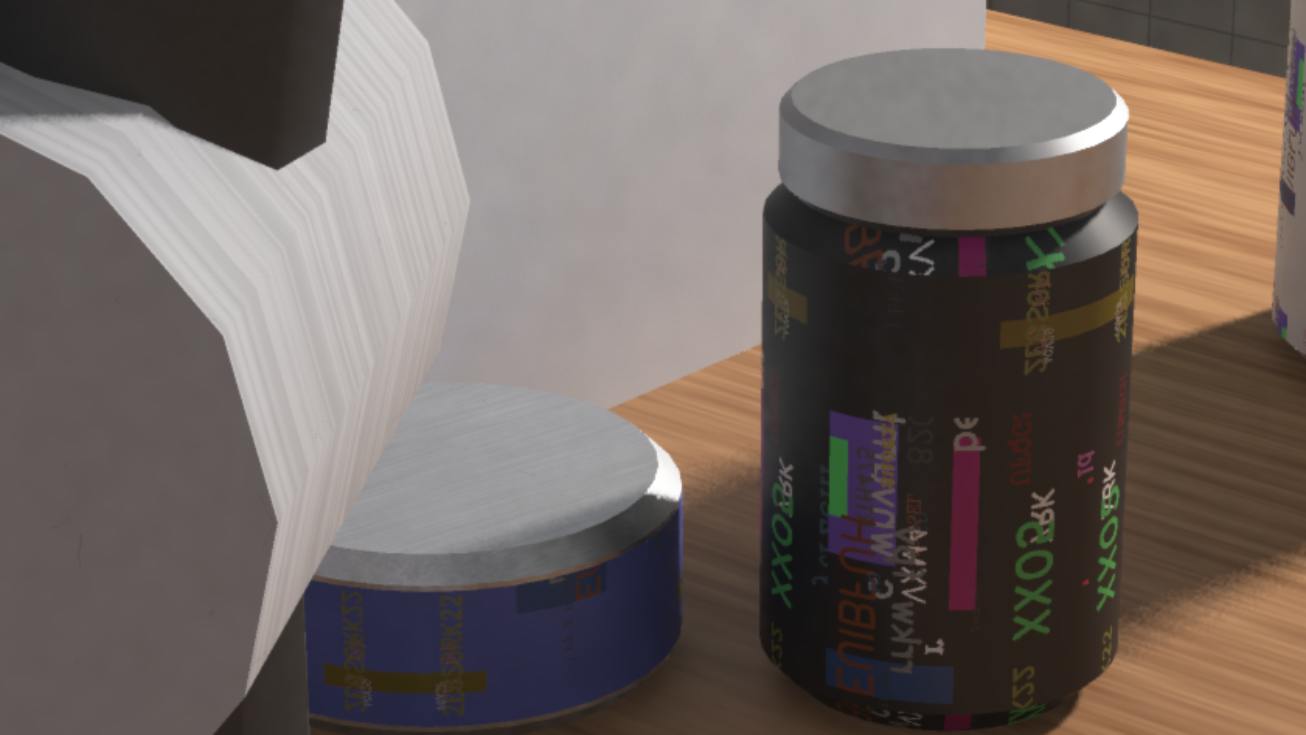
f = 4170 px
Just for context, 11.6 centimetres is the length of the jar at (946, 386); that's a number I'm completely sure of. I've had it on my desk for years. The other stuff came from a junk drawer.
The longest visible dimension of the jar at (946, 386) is 11.6 centimetres.
